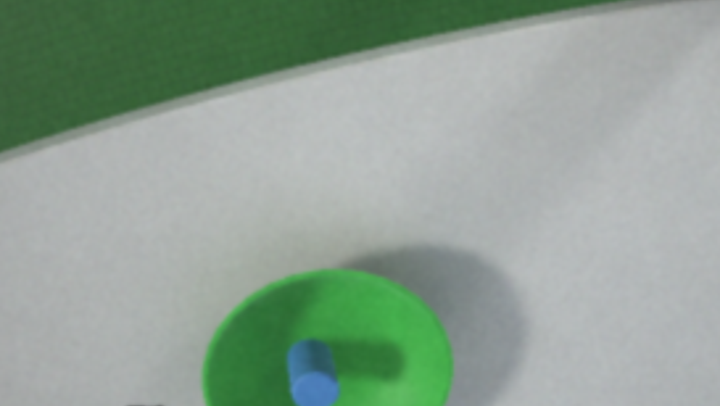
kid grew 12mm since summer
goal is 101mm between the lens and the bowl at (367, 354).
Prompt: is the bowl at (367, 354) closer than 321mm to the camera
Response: no

